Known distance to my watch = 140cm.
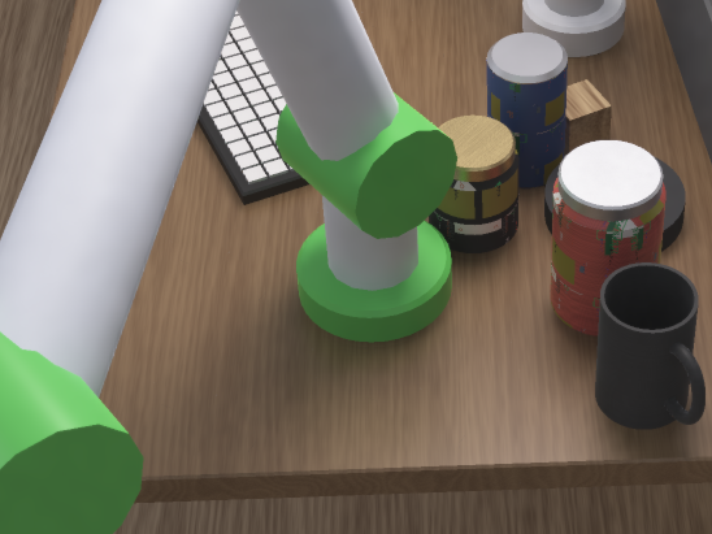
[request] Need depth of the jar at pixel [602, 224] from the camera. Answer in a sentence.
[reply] The jar at pixel [602, 224] has a depth from the camera of 126.4cm.
